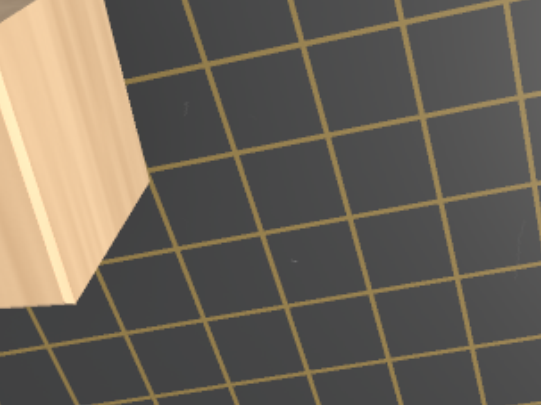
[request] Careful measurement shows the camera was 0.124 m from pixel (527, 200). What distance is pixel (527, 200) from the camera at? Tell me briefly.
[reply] 0.124 m from the camera.
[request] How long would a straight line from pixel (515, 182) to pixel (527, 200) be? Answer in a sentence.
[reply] It comes to 0.004 m.
